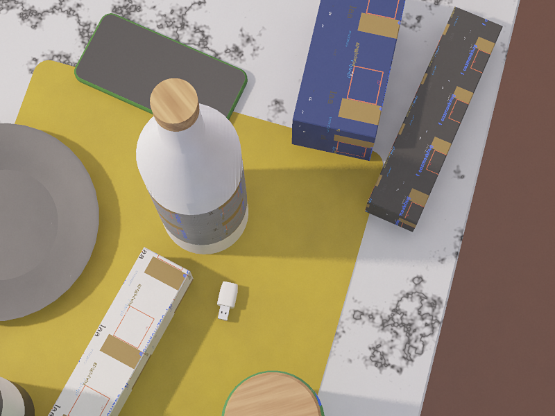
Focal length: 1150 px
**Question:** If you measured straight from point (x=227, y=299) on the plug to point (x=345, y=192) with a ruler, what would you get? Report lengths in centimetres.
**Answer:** 14.3

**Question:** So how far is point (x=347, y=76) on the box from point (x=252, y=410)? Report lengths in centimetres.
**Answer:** 30

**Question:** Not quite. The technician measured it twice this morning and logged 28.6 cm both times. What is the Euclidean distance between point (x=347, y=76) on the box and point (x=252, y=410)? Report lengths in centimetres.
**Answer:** 28.6

